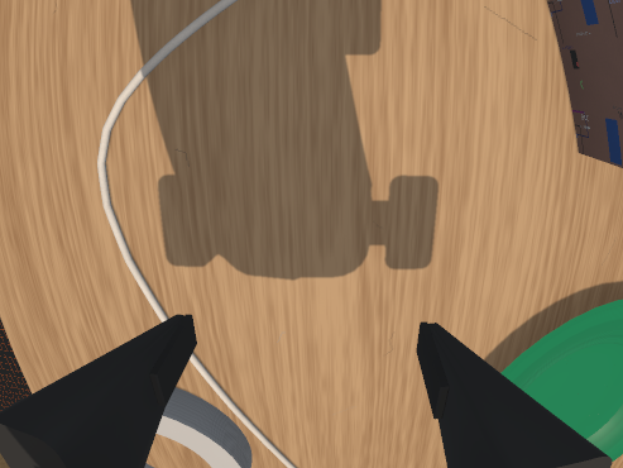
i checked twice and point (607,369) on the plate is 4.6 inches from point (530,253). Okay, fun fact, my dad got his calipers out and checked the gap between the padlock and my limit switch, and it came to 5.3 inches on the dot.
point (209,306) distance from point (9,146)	5.4 inches
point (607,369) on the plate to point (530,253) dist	4.6 inches
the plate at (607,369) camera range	8.2 inches
